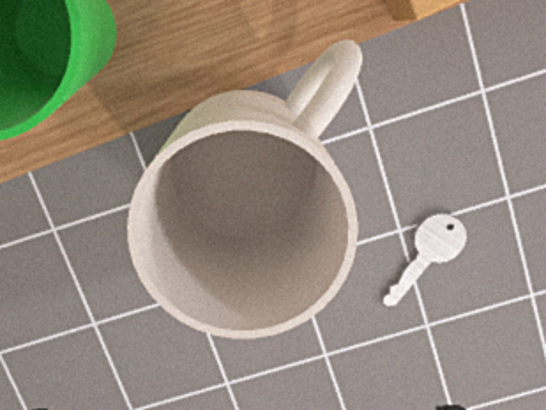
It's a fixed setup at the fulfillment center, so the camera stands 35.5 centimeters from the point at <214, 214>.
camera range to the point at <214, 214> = 35.5 centimeters
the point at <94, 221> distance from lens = 35.9 centimeters
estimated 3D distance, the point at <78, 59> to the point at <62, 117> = 13.4 centimeters
